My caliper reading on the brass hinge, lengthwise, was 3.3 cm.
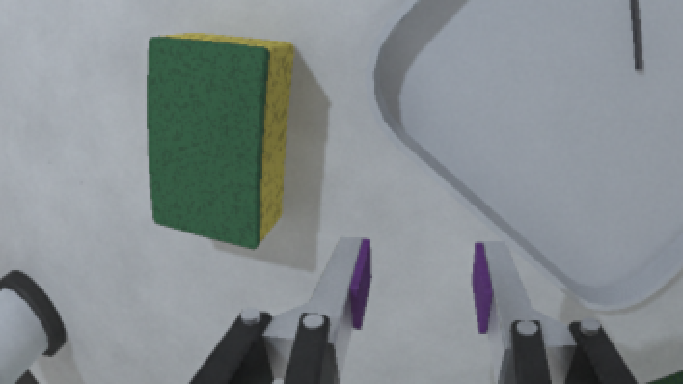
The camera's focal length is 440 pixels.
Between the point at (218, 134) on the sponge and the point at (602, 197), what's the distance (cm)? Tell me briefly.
Straight line: 19.5 cm.

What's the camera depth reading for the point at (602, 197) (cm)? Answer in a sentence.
It's 20 cm away.

